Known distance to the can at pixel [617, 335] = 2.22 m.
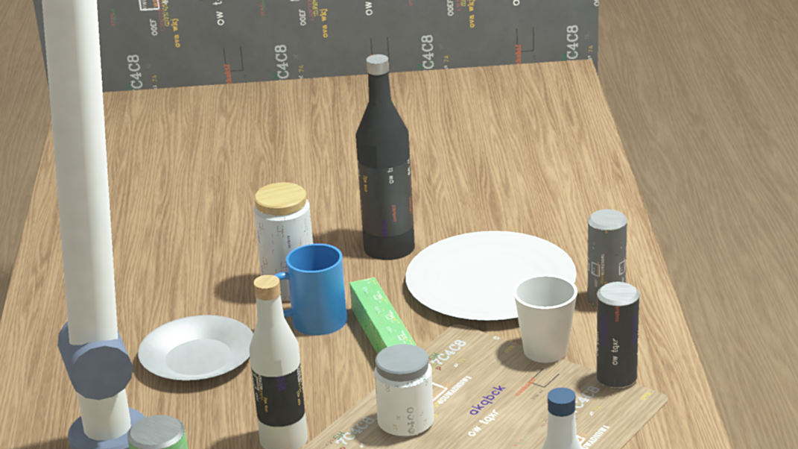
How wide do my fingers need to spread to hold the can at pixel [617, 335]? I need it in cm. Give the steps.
Depth = 222.0 cm (your figure)
Opposite edges: (597, 335), (638, 335)
Size in pixels = 638 − 597 = 41 px
Focal length ≈ 1750 px
Actual size = depth × size in pixels ÷ focal length = 222.0 × 41 ÷ 1750 = 5.2 cm
